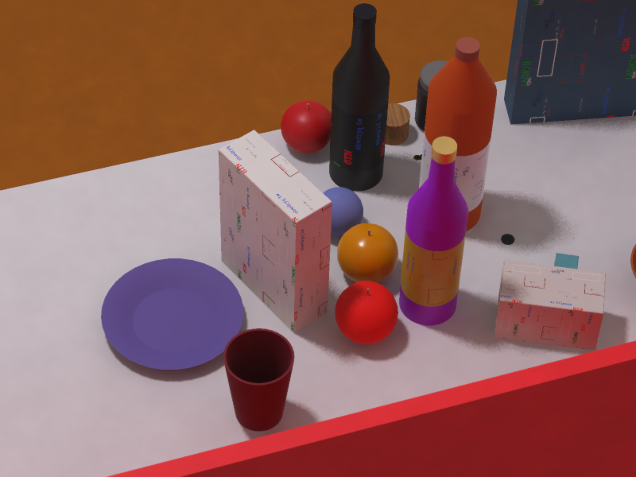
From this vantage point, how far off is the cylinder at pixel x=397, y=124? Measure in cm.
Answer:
256
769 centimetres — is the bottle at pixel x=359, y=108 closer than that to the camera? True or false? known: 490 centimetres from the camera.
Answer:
True.
